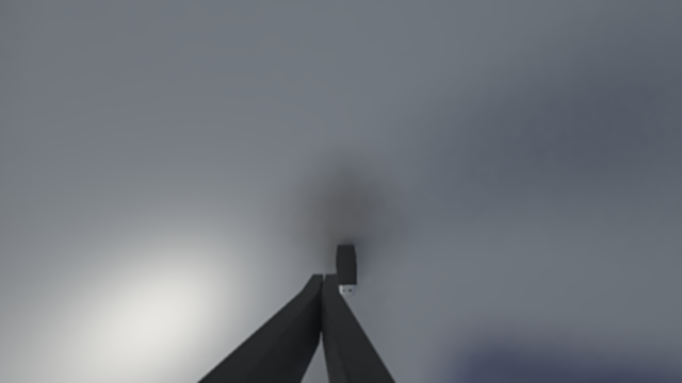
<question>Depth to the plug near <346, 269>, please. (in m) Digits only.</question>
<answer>0.155</answer>
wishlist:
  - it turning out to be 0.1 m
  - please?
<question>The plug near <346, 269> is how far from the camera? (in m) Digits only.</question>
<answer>0.155</answer>
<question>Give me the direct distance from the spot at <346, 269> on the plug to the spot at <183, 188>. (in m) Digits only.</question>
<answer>0.103</answer>
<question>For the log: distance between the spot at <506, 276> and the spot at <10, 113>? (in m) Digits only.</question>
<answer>0.298</answer>
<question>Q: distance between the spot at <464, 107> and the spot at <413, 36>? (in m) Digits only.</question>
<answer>0.048</answer>
